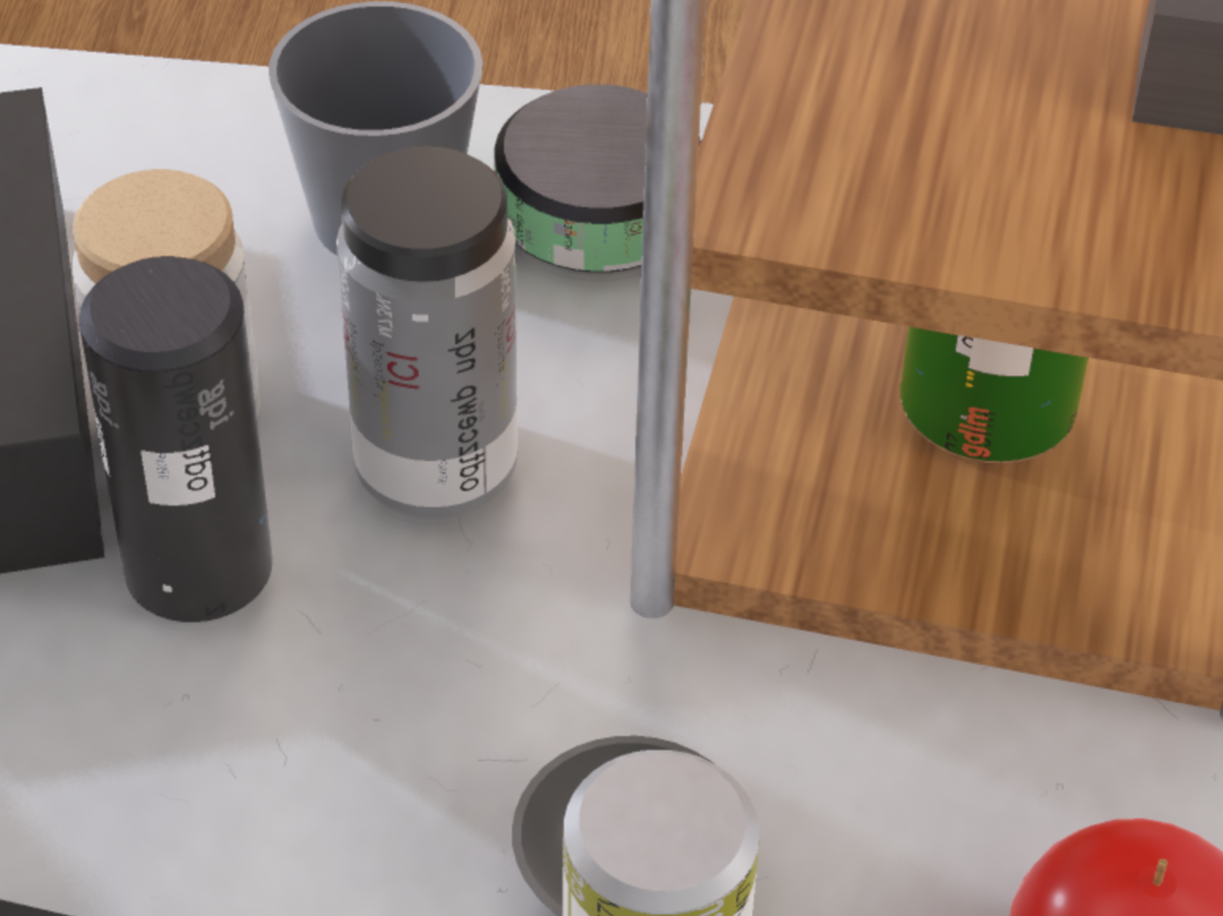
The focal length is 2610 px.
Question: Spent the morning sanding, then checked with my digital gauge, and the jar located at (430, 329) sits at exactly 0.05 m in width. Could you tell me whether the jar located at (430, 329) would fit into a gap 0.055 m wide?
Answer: Yes.

